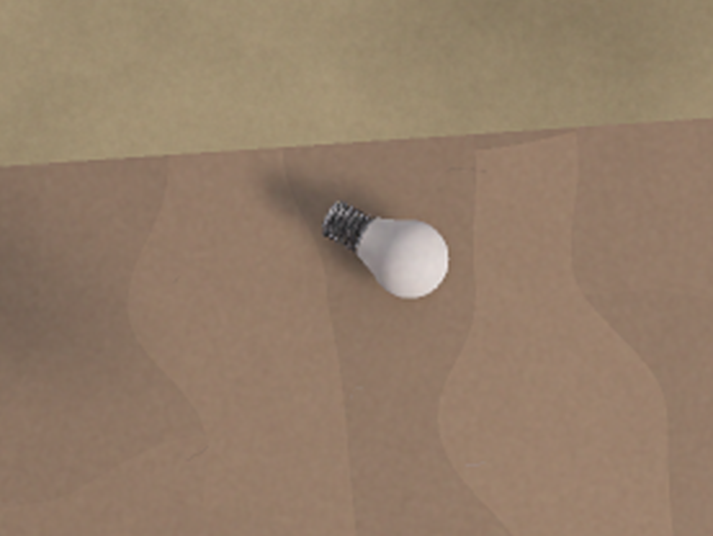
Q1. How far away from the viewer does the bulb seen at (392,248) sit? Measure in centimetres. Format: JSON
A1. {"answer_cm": 24.2}

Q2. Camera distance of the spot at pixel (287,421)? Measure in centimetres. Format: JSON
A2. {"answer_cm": 25.1}

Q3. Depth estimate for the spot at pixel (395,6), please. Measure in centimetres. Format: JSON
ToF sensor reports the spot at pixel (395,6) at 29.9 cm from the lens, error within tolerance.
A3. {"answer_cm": 29.9}

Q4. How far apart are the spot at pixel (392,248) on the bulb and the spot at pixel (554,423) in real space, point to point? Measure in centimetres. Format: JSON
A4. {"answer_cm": 7.9}

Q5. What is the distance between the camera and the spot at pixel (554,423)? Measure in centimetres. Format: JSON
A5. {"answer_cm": 24.6}

